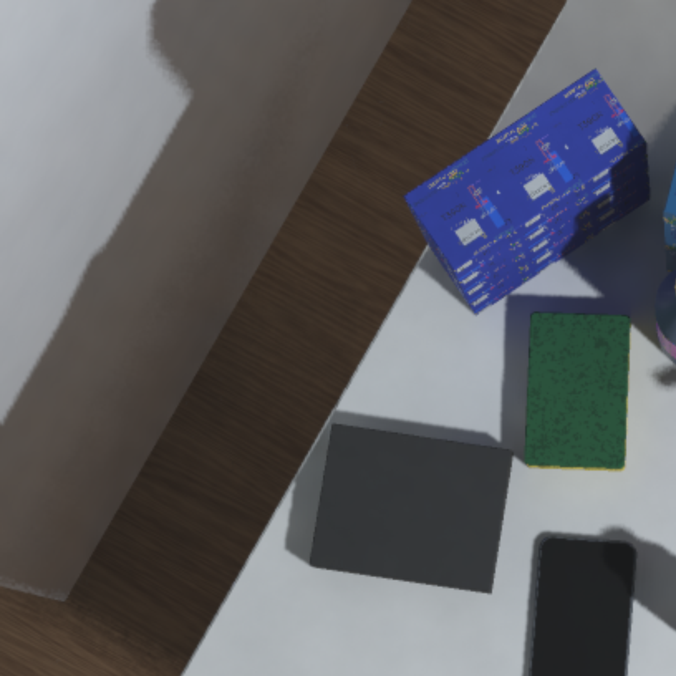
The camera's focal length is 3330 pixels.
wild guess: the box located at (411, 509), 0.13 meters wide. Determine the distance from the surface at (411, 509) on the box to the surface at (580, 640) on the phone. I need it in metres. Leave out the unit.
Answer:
0.16
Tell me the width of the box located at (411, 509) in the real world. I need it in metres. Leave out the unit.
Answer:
0.14
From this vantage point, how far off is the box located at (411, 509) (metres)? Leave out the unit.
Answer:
2.43
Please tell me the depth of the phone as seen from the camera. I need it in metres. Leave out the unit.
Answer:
2.44
